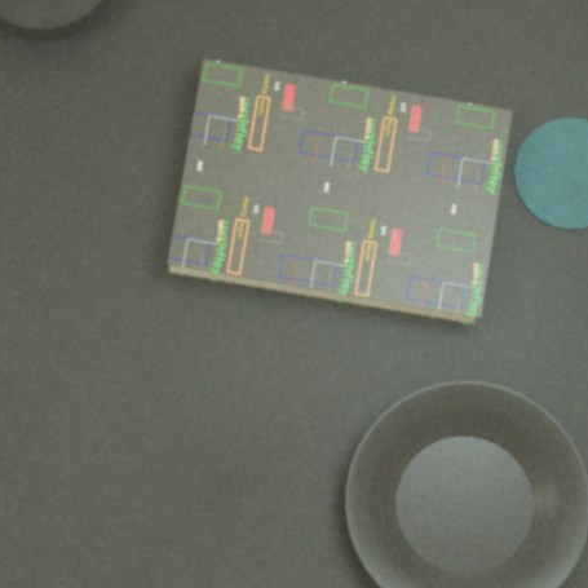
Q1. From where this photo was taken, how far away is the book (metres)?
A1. roughly 1.38 m

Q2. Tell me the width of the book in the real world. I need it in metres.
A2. roughly 0.17 m

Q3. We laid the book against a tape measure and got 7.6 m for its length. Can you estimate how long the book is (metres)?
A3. I think there's been a mix-up: it looks like 0.24 m, not 7.6 m.

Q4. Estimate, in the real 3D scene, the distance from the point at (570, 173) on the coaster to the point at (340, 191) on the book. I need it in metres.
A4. roughly 0.18 m

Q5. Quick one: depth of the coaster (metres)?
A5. roughly 1.41 m

